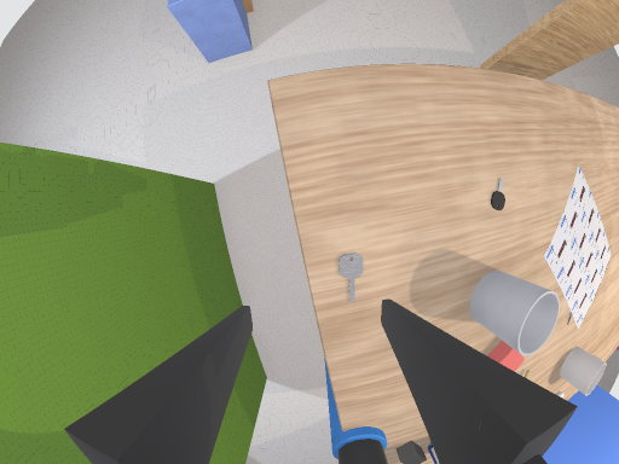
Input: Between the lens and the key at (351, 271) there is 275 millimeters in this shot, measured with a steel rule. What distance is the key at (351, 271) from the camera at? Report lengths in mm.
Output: 275 millimeters
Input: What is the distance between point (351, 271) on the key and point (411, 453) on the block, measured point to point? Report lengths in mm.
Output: roughly 374 millimeters
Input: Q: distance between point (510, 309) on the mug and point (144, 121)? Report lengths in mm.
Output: roughly 1364 millimeters
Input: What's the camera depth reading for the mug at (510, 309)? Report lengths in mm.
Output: roughly 202 millimeters
